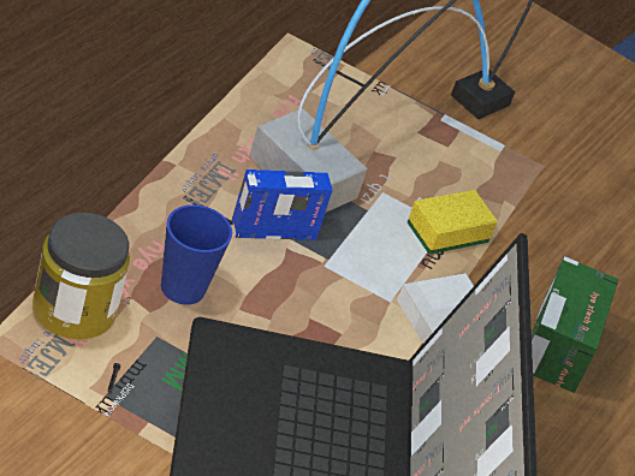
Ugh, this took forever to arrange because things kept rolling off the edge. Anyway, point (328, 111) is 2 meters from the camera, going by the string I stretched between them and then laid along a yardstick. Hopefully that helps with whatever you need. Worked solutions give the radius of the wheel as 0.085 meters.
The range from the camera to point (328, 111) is 2 meters.
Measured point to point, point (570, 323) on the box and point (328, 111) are 0.4 meters apart.
